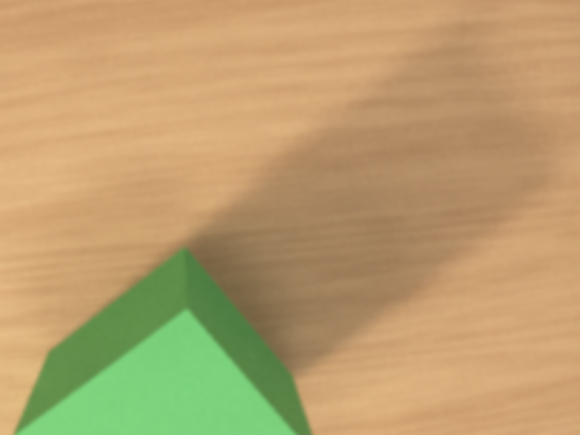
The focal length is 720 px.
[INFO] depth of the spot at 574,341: 22.7 cm
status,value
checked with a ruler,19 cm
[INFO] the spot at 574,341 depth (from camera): 19 cm
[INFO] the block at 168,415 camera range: 13 cm
